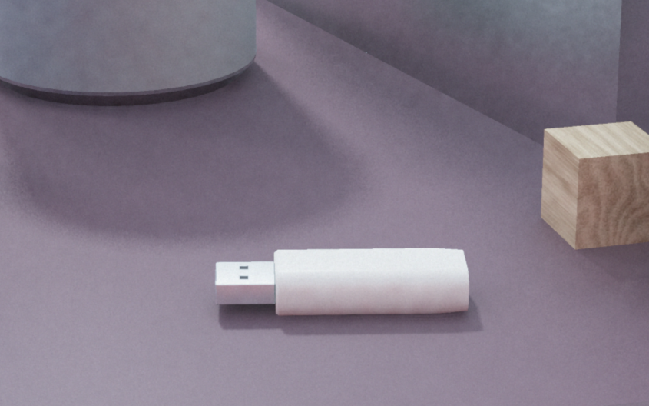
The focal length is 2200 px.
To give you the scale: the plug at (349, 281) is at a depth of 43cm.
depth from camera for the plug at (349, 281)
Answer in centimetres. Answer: 43 cm
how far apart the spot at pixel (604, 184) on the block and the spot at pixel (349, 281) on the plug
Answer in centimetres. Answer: 6.7 cm
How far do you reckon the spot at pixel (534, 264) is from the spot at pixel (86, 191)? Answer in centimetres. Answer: 10.8 cm
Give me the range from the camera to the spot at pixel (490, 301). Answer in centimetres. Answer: 44.2 cm
